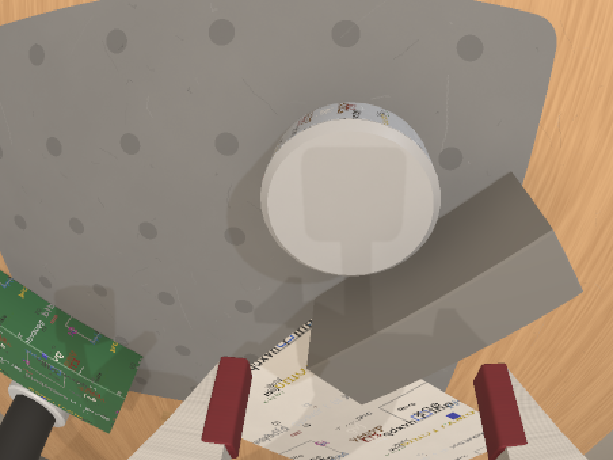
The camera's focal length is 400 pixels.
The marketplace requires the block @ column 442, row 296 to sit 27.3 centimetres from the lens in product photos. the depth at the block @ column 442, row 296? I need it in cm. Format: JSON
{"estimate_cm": 17.4}
